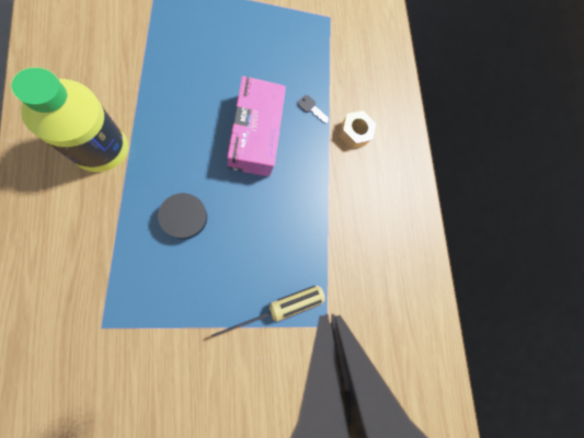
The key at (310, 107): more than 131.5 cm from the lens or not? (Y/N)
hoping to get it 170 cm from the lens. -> N
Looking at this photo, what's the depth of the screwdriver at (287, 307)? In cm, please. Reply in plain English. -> 33.2 cm from the camera.
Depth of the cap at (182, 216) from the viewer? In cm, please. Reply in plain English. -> Its depth is about 33.1 cm.
